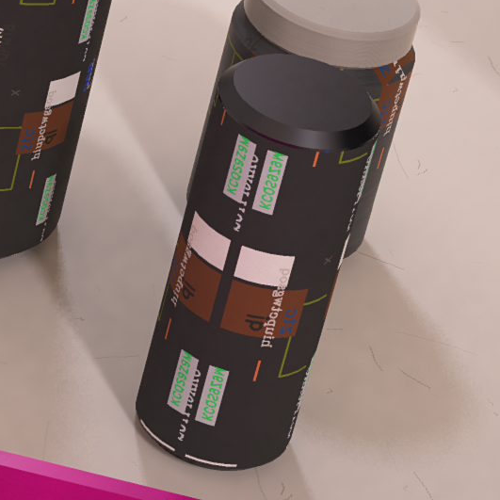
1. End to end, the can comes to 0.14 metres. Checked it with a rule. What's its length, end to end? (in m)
0.14
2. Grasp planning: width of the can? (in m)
0.05
